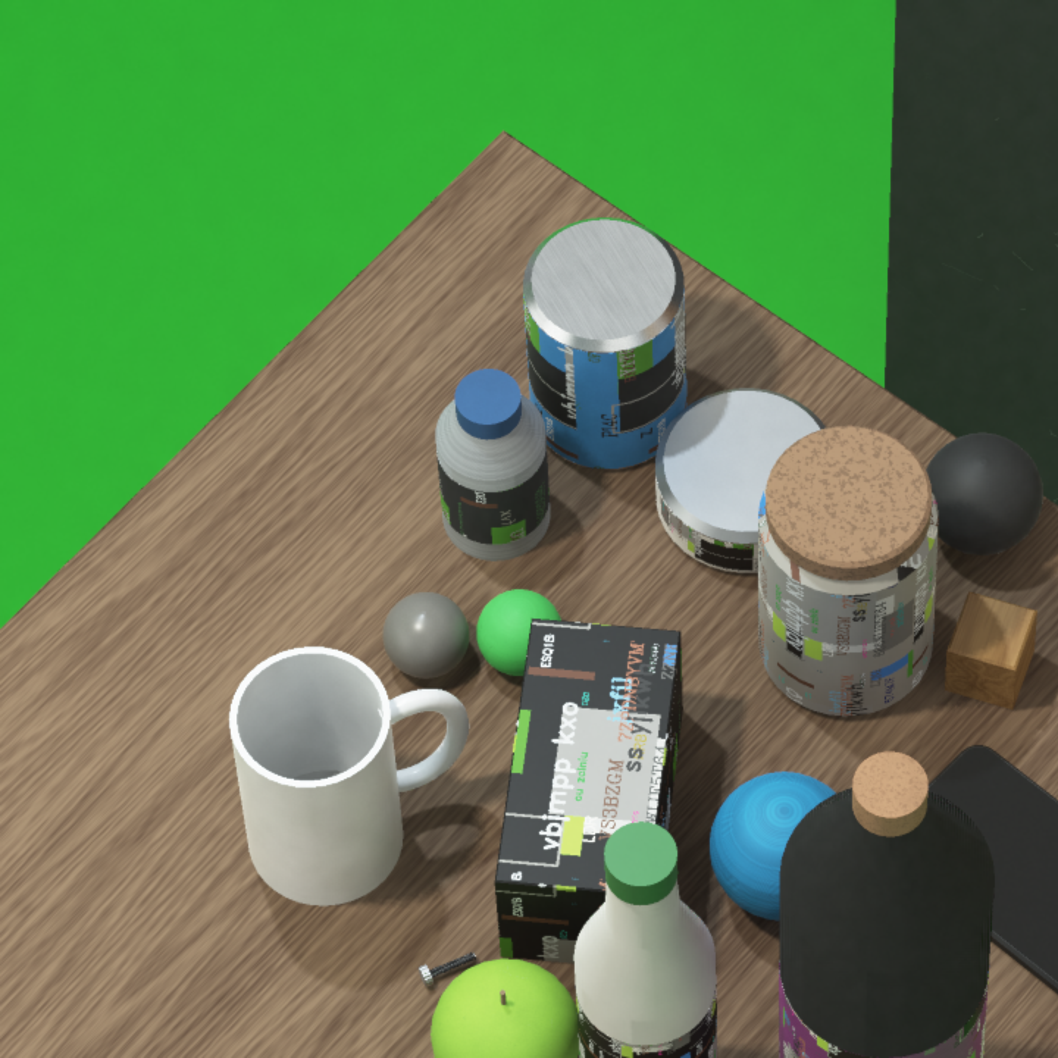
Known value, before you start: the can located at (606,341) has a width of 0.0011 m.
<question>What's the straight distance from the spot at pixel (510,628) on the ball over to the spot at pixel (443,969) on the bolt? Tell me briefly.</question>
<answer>Somewhere around 0.16 m.</answer>
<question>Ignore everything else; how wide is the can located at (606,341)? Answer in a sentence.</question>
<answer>About 0.07 m, going by the photo. Is 0.0011 m a typo?</answer>
